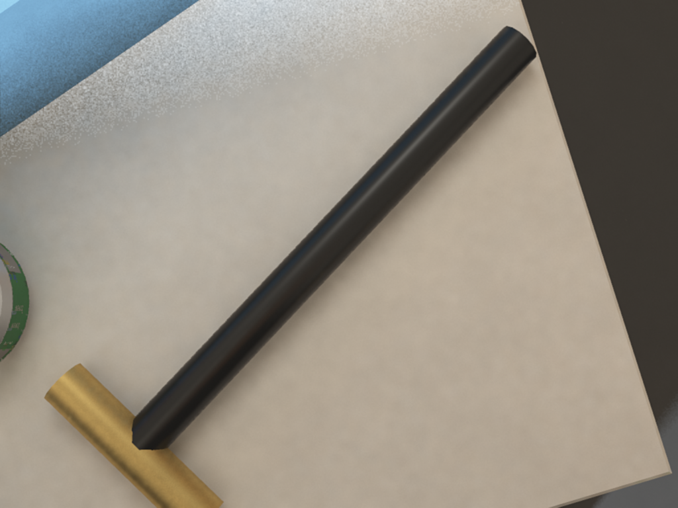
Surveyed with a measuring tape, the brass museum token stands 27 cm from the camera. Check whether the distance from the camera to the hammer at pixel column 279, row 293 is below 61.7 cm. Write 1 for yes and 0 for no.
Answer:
1
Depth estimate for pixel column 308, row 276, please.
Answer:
I'd estimate 49.6 cm.
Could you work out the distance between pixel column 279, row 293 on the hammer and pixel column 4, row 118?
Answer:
approx 18.3 cm
